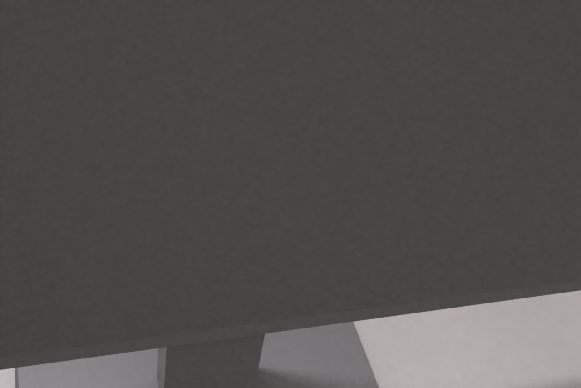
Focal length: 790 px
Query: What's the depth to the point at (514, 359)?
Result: roughly 54.9 cm
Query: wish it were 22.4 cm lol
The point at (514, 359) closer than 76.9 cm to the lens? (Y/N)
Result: Y
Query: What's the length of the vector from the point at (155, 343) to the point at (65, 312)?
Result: roughly 5.5 cm
